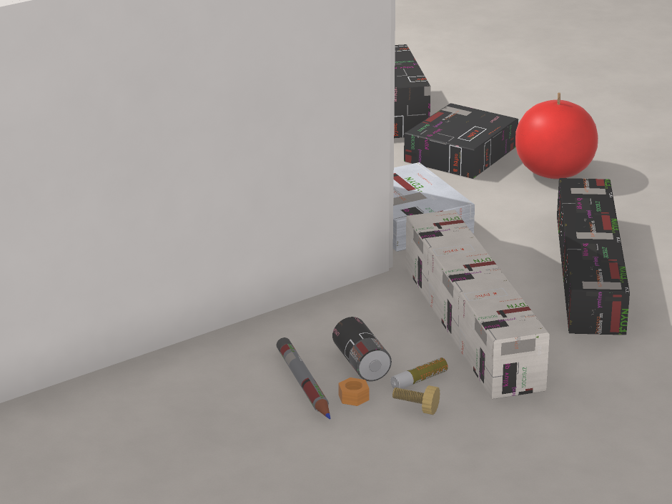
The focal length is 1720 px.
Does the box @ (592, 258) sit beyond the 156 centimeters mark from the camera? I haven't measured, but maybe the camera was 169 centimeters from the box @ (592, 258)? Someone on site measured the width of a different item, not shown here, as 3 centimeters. No.
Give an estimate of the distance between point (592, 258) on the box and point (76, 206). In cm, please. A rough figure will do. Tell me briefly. Roughly 39 centimeters in a straight line.
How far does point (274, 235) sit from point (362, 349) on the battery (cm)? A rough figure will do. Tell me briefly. About 13 centimeters apart.
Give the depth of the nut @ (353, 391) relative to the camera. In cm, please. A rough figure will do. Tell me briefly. Estimated at 118 centimeters.
